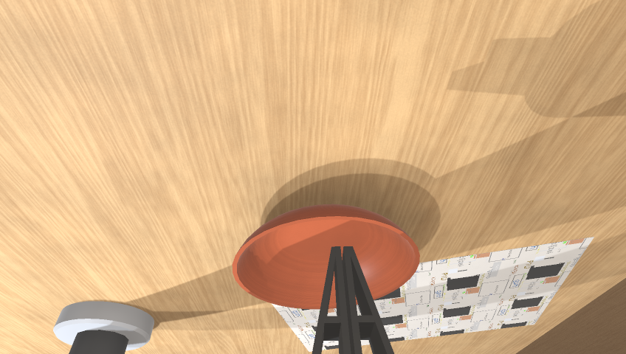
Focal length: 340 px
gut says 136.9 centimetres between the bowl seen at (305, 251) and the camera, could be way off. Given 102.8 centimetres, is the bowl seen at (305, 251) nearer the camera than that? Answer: Yes.
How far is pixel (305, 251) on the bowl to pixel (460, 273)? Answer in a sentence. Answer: The straight-line distance between pixel (305, 251) on the bowl and pixel (460, 273) is 15.7 centimetres.
